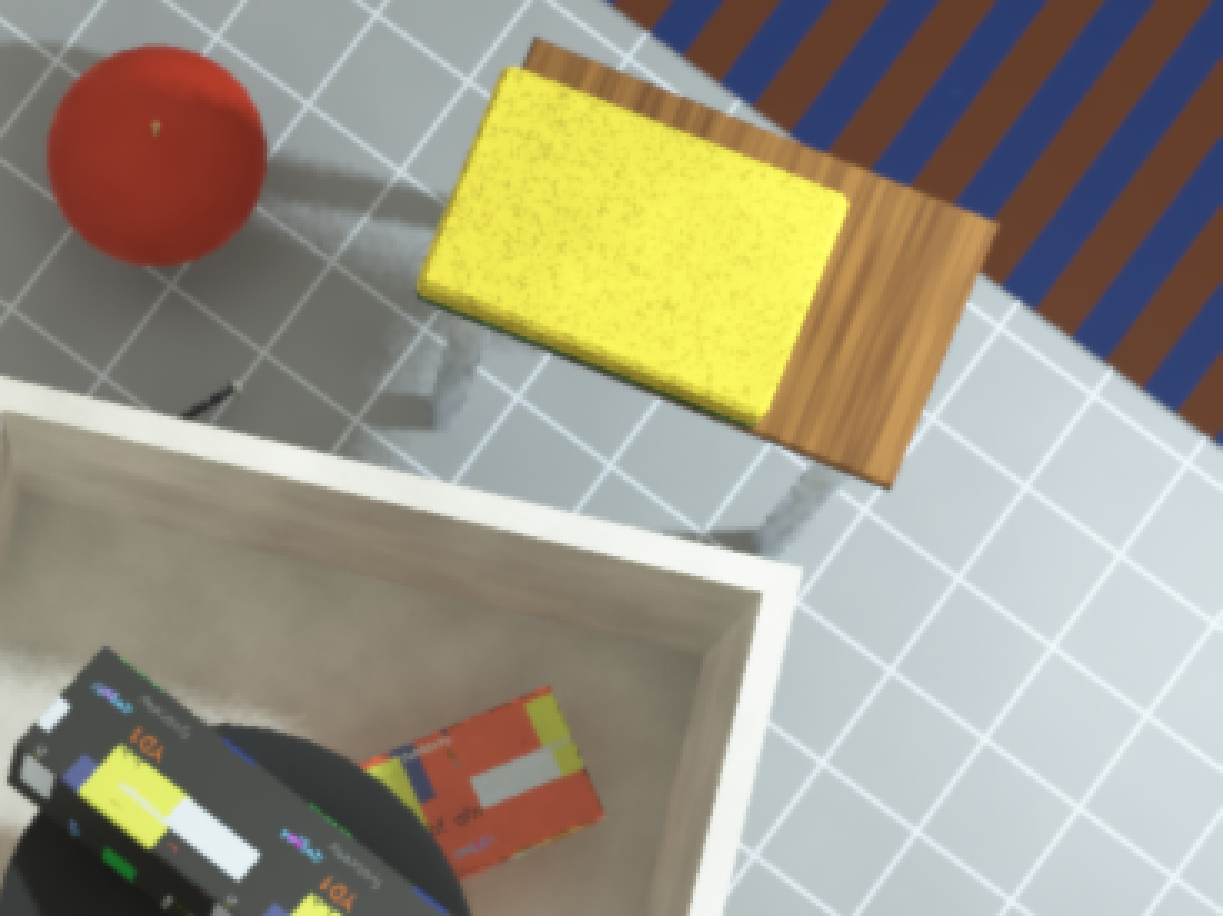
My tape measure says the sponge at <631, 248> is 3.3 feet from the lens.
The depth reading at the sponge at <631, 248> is 3.3 feet.
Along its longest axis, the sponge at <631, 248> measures 0.3 feet.
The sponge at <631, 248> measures 0.2 feet across.
